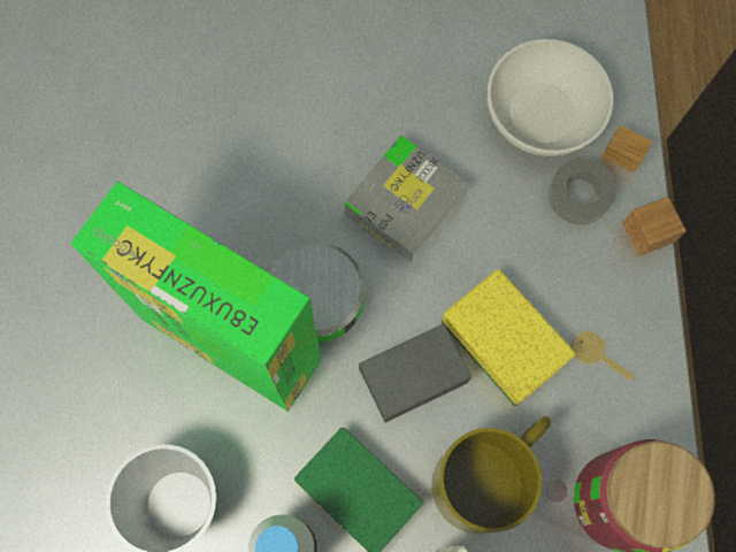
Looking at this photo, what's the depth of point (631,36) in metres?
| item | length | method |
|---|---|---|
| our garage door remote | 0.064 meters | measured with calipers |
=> 0.919 meters
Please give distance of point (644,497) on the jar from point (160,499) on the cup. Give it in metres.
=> 0.392 meters
